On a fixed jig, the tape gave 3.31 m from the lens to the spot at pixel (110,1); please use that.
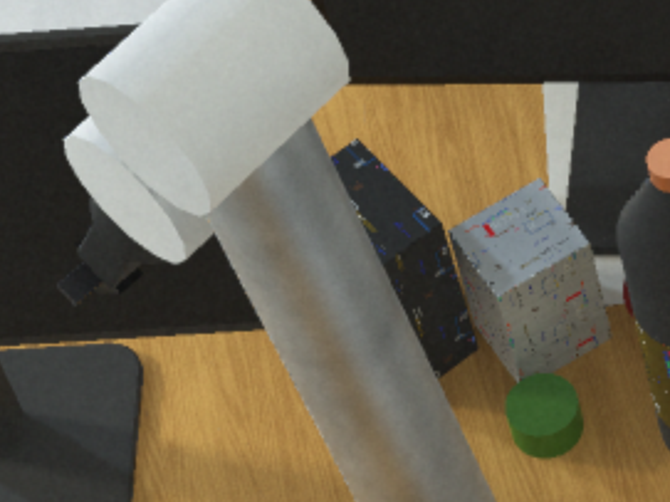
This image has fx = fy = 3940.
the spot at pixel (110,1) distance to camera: 3.31 m
